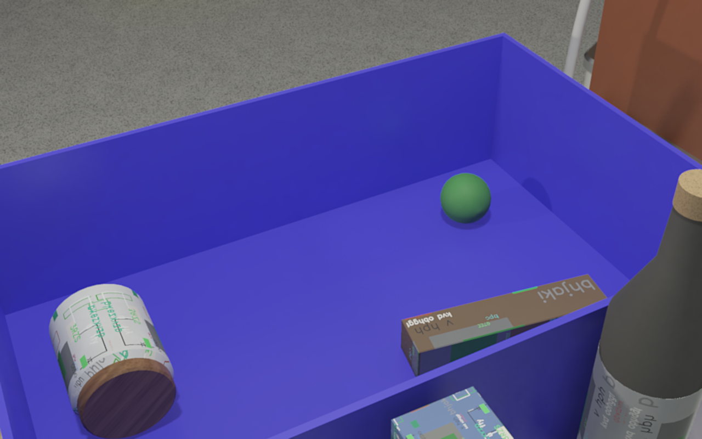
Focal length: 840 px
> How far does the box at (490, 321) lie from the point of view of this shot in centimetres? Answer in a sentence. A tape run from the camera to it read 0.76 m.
It's 76 cm away.
